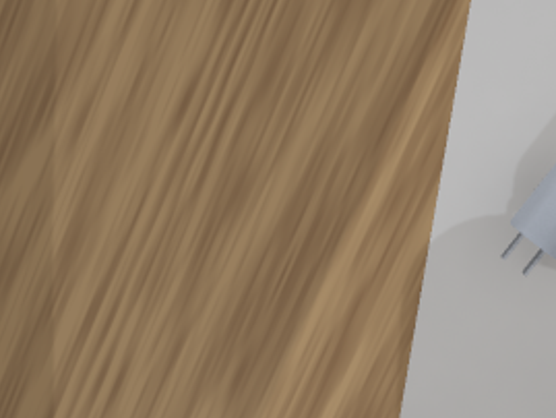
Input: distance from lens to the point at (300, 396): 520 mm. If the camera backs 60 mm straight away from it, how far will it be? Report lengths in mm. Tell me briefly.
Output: Going by the figure you gave, it's 580 mm.
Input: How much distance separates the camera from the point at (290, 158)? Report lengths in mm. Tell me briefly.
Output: It's 496 mm away.
